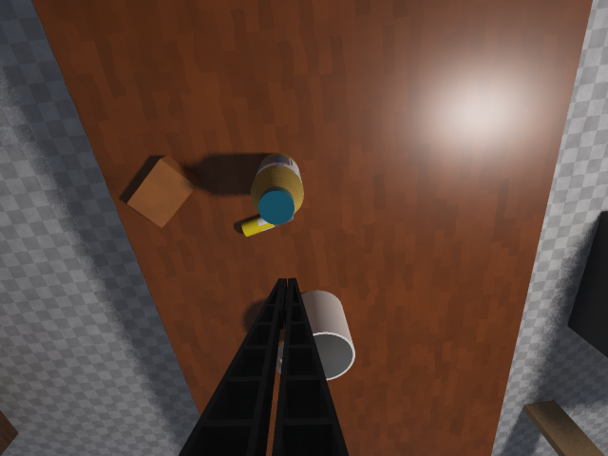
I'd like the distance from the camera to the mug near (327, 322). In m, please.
0.37 m
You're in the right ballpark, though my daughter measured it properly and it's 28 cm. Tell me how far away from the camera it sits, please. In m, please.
0.28 m
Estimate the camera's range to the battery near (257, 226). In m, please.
0.278 m
